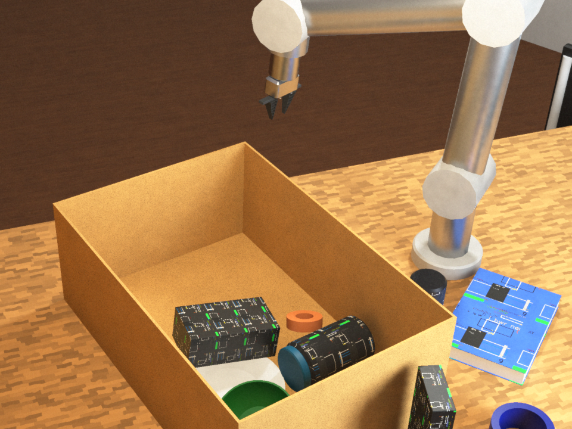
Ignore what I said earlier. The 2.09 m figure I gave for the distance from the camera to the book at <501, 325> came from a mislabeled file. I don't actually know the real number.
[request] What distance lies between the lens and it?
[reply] about 1.78 m
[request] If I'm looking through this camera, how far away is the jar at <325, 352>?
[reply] about 1.62 m
